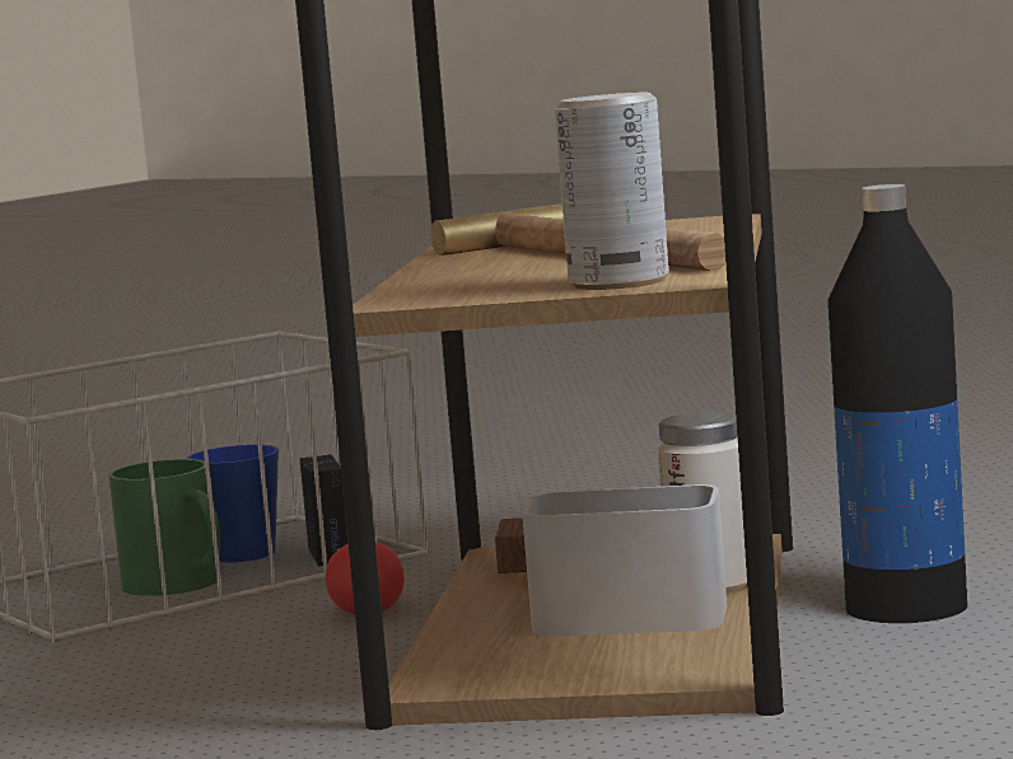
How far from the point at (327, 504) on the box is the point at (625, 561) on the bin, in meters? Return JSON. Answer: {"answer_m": 0.43}
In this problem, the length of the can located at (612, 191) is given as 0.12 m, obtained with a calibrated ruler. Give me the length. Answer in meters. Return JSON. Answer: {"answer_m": 0.12}
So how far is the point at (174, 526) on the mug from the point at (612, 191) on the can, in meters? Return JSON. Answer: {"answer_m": 0.61}
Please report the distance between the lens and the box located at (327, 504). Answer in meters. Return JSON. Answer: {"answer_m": 2.07}
